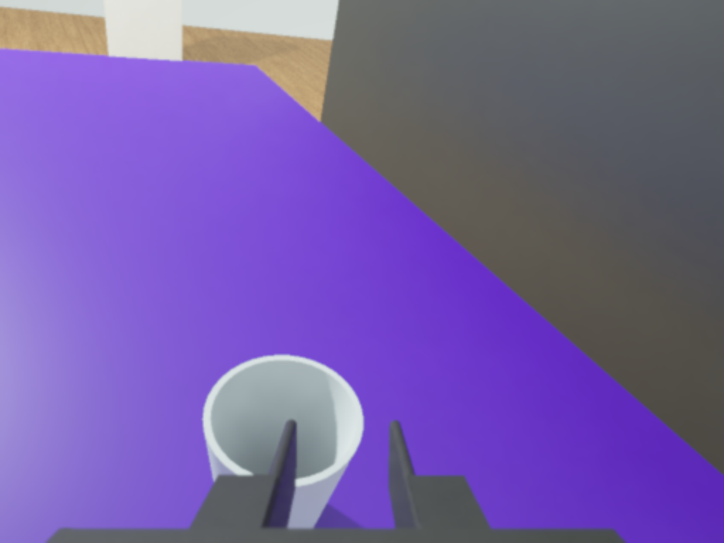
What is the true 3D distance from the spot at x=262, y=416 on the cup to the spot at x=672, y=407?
21 inches
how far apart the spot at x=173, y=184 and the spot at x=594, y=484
It's about 20.2 inches.
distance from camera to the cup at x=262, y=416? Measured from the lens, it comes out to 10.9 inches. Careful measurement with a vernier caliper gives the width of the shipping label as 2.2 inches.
The camera is 10.9 inches from the cup at x=262, y=416.
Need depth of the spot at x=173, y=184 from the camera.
The depth is 22.6 inches.
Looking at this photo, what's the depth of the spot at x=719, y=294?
It's 20.7 inches away.
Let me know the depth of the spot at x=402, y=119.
The camera is 37.2 inches from the spot at x=402, y=119.
